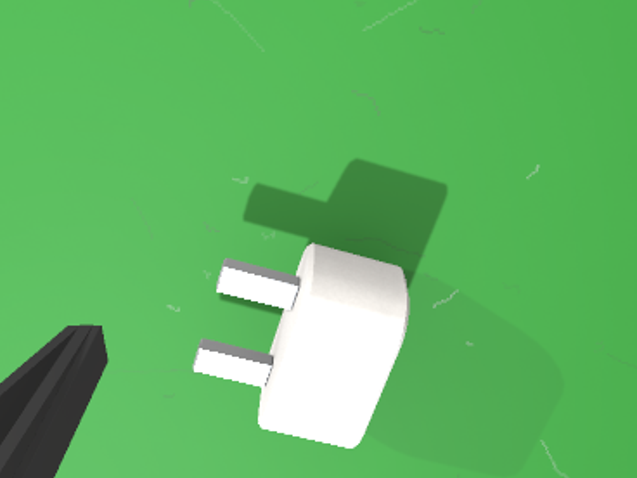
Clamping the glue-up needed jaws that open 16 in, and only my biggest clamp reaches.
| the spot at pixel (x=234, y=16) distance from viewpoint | 5.7 in |
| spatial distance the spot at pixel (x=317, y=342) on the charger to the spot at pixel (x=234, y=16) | 2.7 in |
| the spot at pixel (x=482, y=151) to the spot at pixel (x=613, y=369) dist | 2.8 in |
